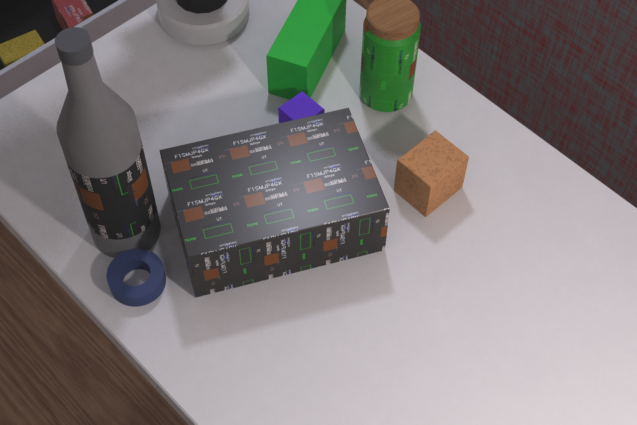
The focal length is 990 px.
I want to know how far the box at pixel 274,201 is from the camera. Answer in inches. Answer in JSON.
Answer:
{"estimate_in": 40.3}
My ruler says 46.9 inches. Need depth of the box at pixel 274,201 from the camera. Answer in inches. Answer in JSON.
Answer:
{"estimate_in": 46.9}
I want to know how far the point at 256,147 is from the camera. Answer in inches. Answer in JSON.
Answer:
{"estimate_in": 48.7}
